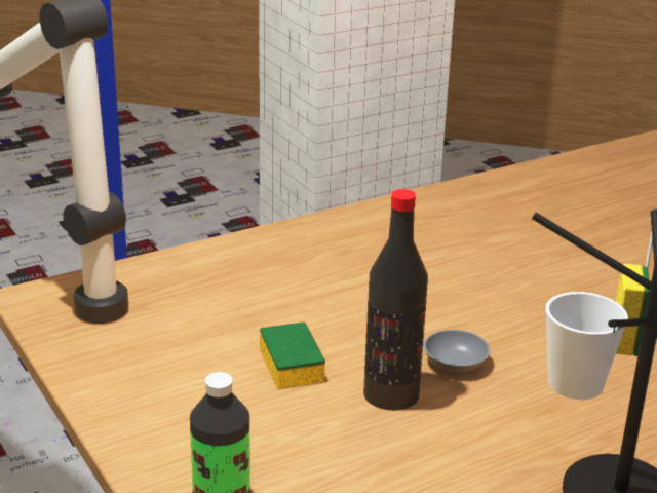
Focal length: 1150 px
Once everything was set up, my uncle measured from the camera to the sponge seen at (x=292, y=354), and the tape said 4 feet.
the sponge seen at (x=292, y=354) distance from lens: 4 feet
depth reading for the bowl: 4 feet
